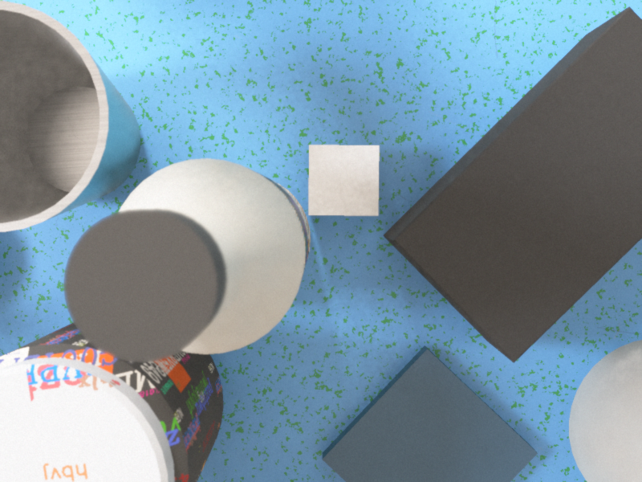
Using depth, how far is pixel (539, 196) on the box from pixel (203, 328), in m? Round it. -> 0.21 m.
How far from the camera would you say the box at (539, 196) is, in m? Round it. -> 0.34 m.
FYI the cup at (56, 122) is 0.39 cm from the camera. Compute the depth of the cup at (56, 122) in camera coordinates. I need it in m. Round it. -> About 0.39 m, going by the photo. Is 0.39 cm a typo?
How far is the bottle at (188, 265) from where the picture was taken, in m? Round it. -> 0.16 m.
